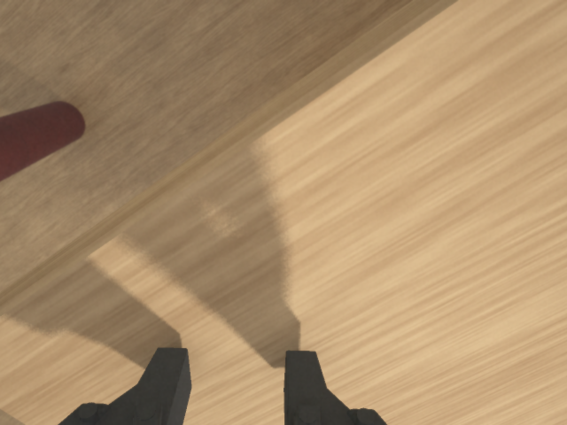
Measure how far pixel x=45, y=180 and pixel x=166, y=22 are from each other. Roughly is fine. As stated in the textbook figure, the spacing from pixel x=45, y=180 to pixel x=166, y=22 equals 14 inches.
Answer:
From what you told me, 14 inches.
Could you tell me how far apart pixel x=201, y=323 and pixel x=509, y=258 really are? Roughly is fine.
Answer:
I get 3 inches.
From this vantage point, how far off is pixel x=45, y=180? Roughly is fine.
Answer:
The camera is 25 inches from pixel x=45, y=180.
